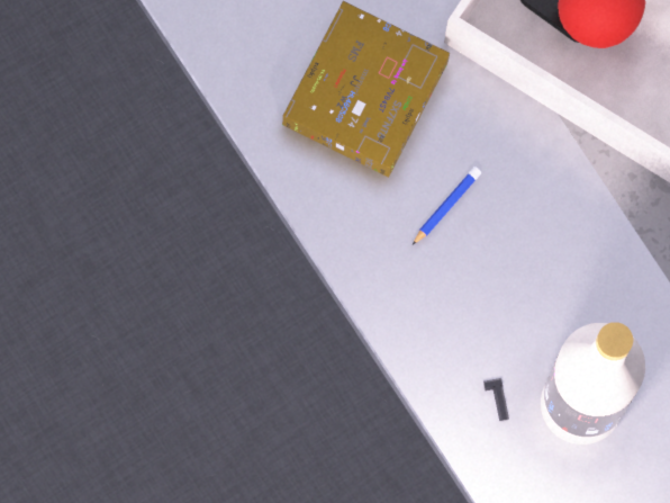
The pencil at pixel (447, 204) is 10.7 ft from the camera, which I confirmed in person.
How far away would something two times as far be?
21.4 ft
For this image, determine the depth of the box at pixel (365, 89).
~10.7 ft
